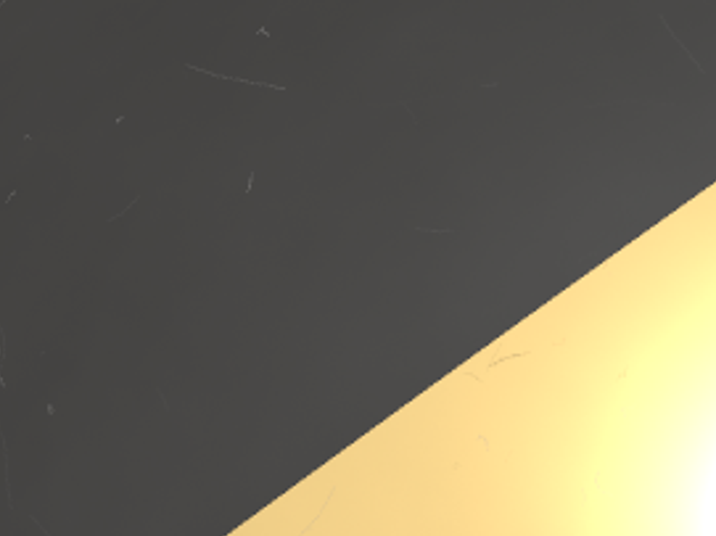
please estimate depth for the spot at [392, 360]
Depth: 6.7 in.
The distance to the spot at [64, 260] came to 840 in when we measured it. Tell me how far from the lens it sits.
Roughly 8.8 in. The 840 in figure must have the wrong number or unit.
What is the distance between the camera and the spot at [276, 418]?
The camera is 6.8 in from the spot at [276, 418].
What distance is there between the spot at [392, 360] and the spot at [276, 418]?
~1.2 in
